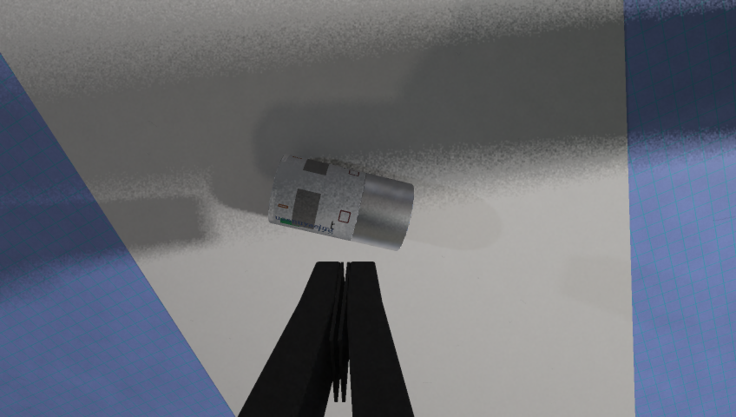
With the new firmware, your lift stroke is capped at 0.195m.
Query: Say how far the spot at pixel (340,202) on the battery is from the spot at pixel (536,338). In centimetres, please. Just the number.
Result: 15.8
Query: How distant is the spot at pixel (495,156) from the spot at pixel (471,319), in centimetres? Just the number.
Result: 10
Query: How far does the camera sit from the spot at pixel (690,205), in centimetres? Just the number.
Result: 19.1
